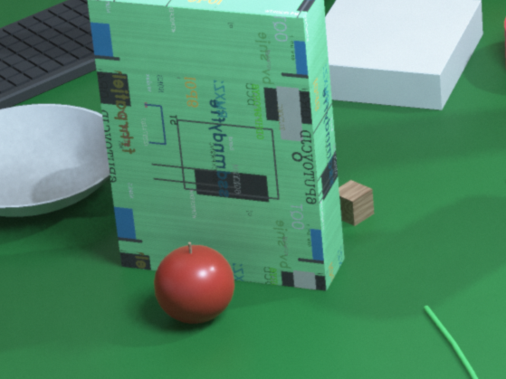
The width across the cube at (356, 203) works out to 0.03 m.
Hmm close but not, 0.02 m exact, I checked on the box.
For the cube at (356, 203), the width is 0.02 m.
